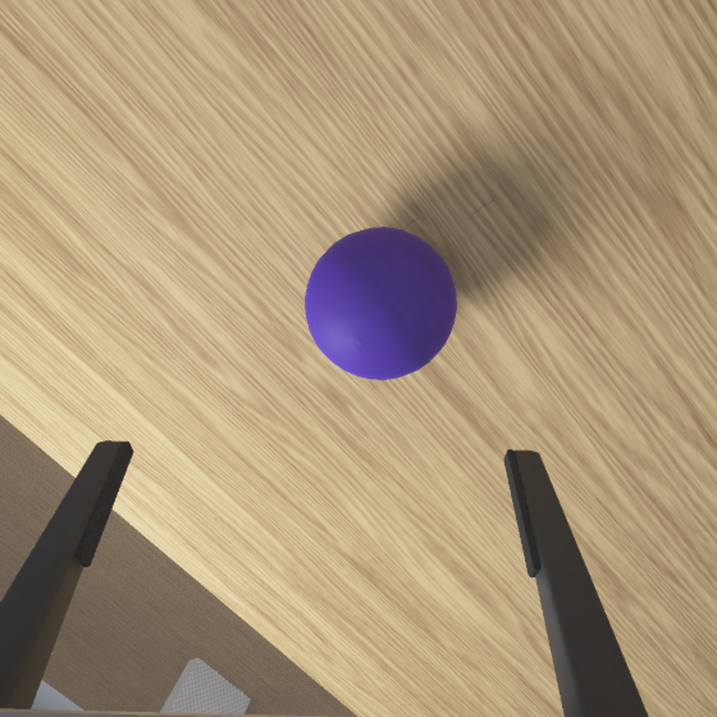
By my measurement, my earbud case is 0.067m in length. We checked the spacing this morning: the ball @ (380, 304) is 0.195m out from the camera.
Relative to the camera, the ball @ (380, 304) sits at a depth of 0.195m.
